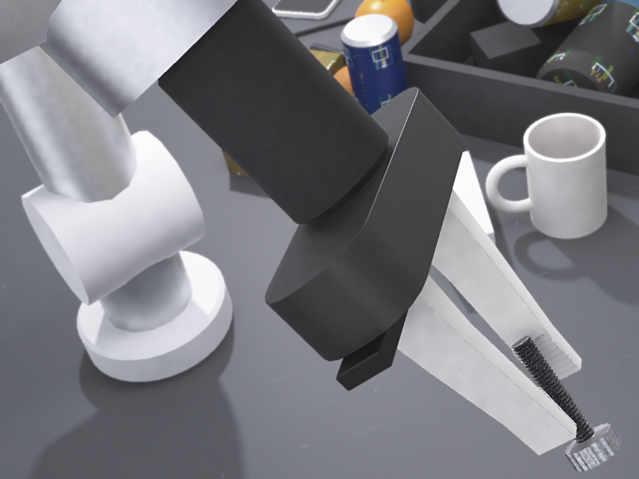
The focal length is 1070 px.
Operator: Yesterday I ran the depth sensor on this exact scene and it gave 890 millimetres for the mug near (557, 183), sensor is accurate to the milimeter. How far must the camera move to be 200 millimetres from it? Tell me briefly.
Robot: Going by the figure you gave, it's 690 millimetres.
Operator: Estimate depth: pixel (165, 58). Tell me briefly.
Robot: 296 millimetres.
